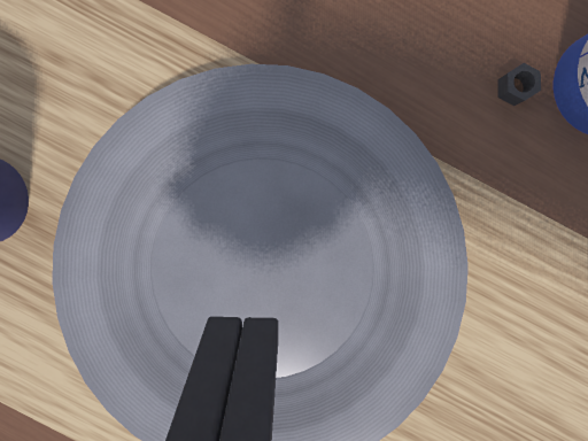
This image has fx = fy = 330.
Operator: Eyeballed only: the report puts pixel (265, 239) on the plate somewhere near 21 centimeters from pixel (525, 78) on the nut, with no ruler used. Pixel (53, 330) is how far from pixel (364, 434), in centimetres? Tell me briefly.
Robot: The vector from pixel (364, 434) to pixel (53, 330) has a length of 16.8 centimeters.
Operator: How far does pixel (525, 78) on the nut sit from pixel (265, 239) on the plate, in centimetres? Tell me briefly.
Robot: From pixel (265, 239) on the plate to pixel (525, 78) on the nut it is 15.4 centimeters.
